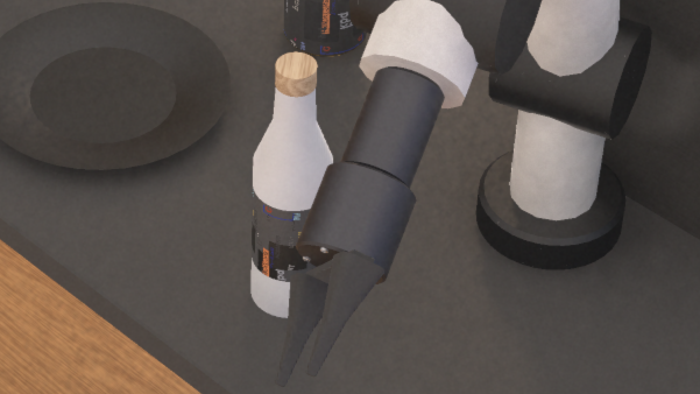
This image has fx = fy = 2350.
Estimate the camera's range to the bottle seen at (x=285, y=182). 5.7 feet
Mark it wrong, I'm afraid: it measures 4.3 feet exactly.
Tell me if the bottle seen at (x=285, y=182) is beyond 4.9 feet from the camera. No
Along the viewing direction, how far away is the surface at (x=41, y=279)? 7.2 feet
